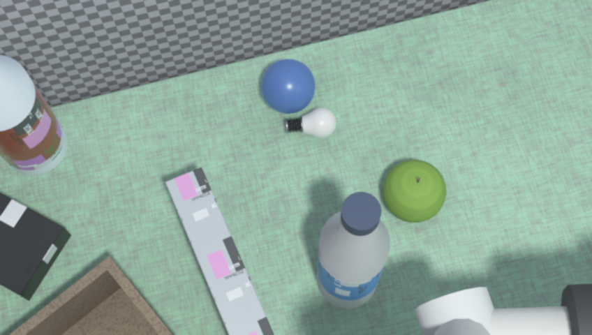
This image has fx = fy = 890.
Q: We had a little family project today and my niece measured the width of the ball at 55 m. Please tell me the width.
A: It looks closer to 55 mm, so I'd double-check that 55 m.
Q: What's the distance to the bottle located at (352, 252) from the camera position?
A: approx. 718 mm
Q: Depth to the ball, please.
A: approx. 898 mm
